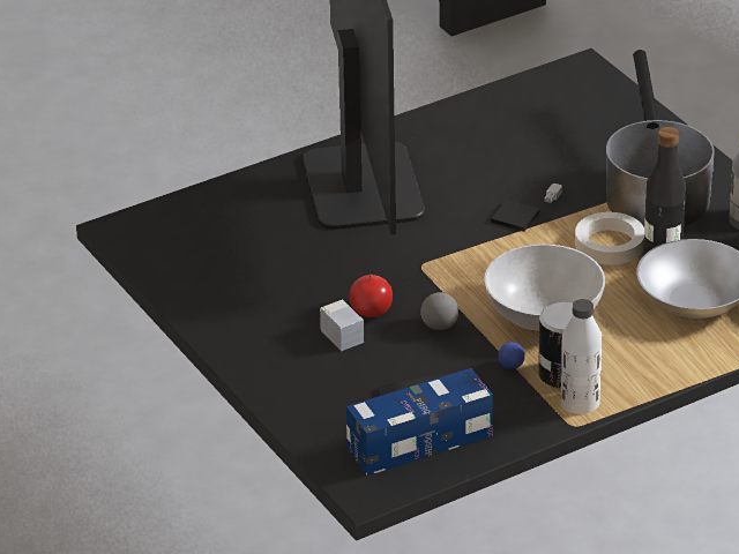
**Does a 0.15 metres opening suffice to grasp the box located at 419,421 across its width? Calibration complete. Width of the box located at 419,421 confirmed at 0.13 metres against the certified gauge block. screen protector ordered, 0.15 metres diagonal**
Yes.

